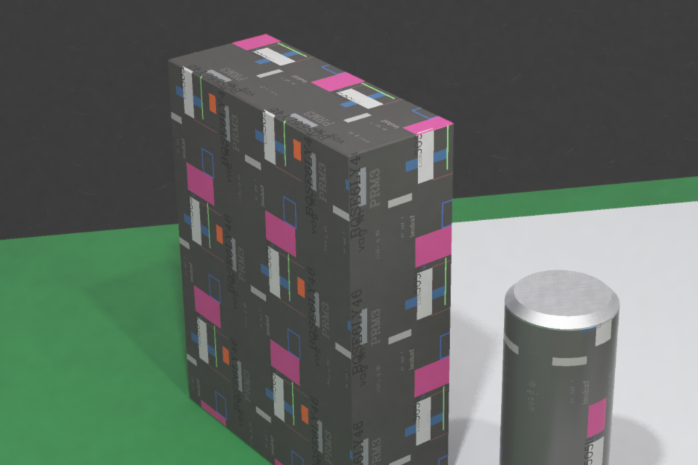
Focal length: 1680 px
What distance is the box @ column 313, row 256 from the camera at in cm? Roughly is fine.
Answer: 80
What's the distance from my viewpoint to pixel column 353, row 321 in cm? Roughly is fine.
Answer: 79
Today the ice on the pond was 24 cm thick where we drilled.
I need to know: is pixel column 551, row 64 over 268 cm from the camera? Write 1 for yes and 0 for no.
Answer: 1
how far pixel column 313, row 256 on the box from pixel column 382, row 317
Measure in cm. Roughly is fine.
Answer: 4
